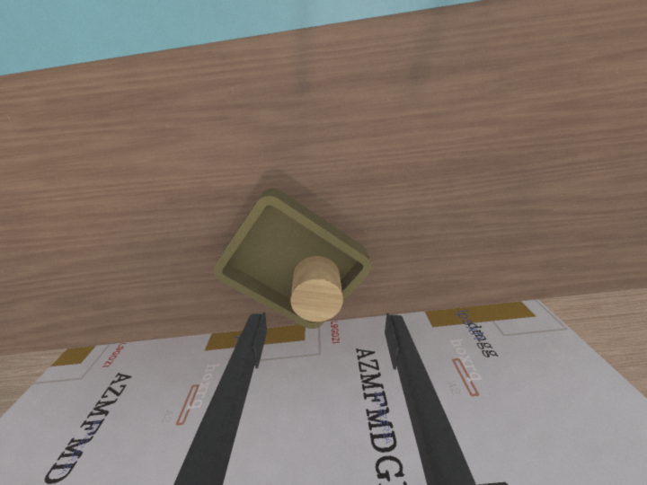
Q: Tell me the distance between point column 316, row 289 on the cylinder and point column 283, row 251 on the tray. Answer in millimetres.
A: Around 48mm
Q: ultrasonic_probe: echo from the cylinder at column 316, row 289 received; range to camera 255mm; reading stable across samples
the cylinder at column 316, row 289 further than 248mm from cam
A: Yes
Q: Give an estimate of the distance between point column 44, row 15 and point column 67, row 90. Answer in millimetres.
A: Around 45mm
